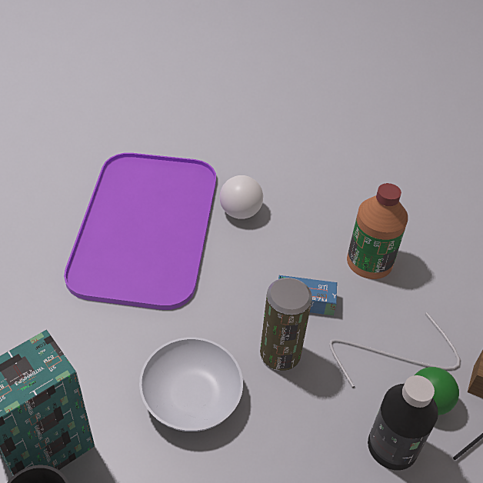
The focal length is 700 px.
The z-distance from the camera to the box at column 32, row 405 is 694 mm.
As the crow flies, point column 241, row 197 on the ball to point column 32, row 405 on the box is 465 mm.
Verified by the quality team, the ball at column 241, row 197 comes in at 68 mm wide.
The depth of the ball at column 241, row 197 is 1110 mm.
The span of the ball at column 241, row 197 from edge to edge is 68 mm.
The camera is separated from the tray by 1140 mm.
